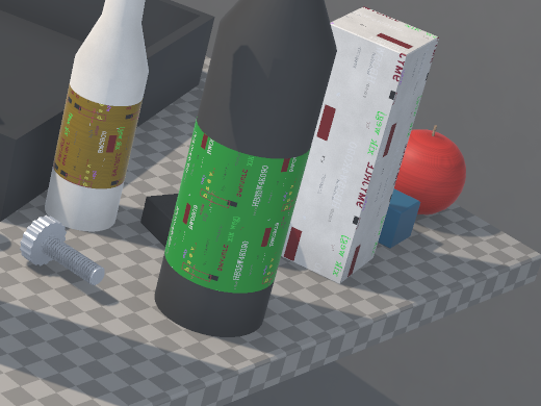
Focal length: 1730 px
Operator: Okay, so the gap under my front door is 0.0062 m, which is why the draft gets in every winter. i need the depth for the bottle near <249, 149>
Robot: The camera is 1.25 m from the bottle near <249, 149>.
